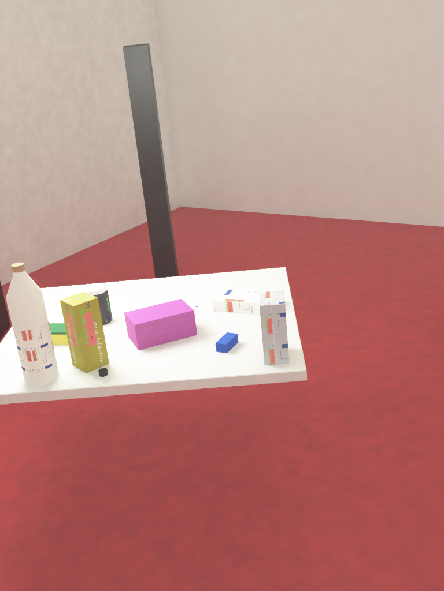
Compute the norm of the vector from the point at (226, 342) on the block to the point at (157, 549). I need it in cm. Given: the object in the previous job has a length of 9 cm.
~69 cm
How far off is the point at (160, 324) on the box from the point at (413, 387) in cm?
~131 cm
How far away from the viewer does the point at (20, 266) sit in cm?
~172 cm
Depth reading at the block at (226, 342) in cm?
~187 cm
